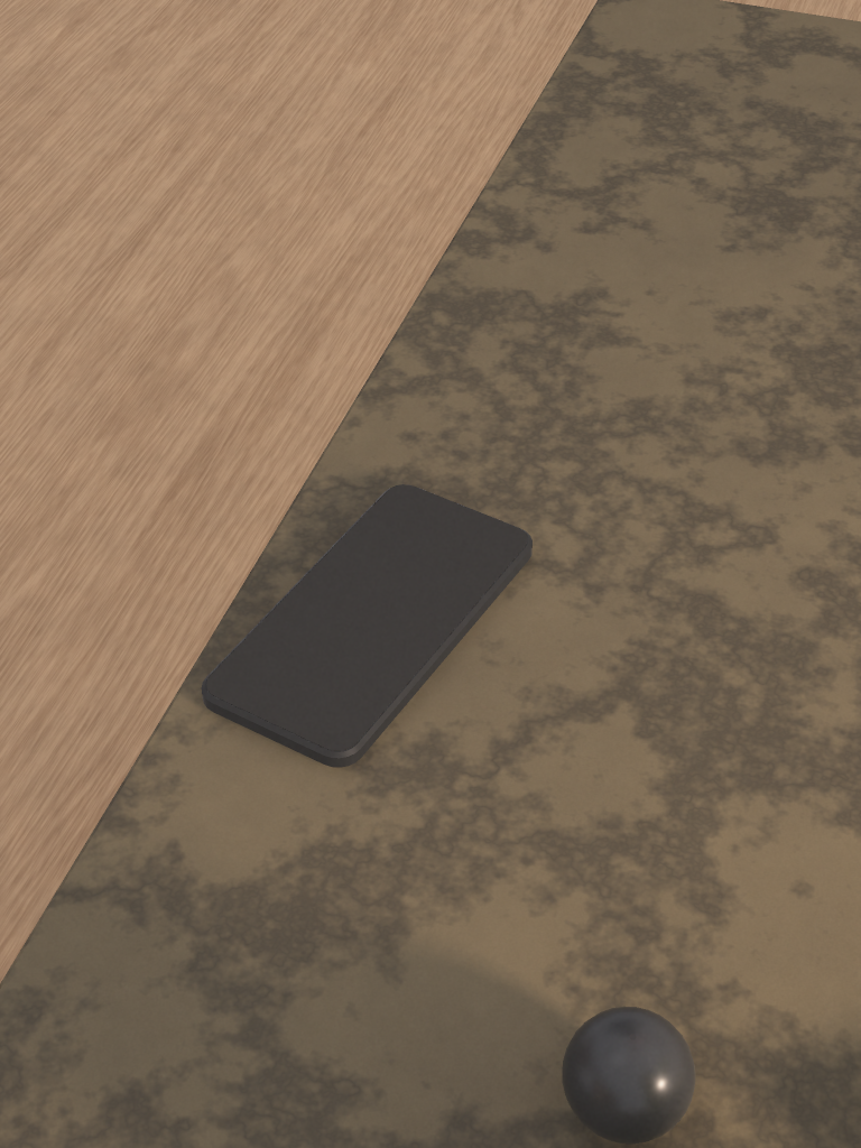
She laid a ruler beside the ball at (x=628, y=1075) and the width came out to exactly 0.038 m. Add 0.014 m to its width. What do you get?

0.052 m

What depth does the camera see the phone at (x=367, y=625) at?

0.723 m

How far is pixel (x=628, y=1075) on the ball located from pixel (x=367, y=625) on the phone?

0.227 m

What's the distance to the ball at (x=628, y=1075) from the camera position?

0.55 m

